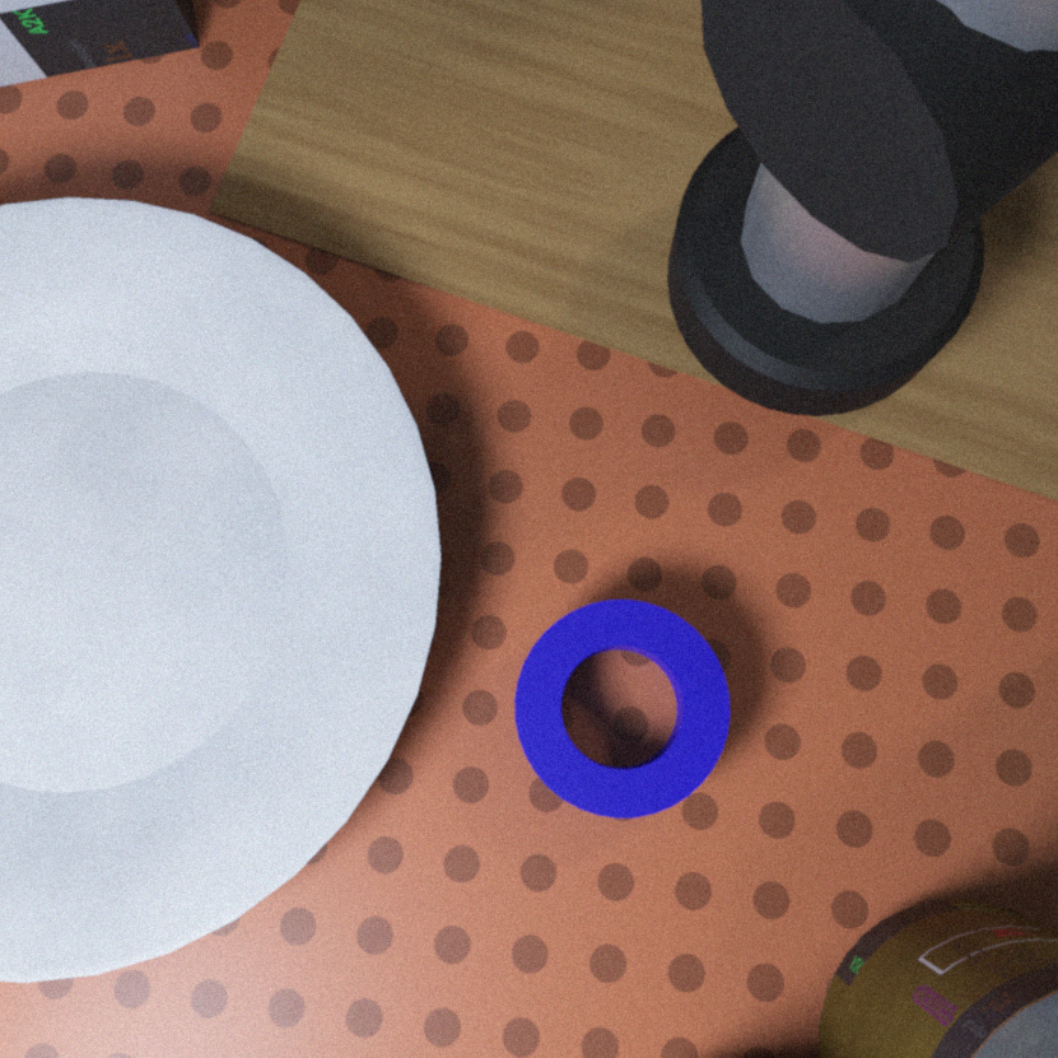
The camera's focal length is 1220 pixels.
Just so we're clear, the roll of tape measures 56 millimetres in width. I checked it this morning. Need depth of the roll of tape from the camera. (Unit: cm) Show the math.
Physical size ≈ 5.6 cm (your figure)
Endpoints: (514, 709), (728, 709)
Size in pixels = 728 − 514 = 214 px
Distance = focal length × physical size ÷ size in pixels = 1220 × 5.6 ÷ 214 = 31.9 cm
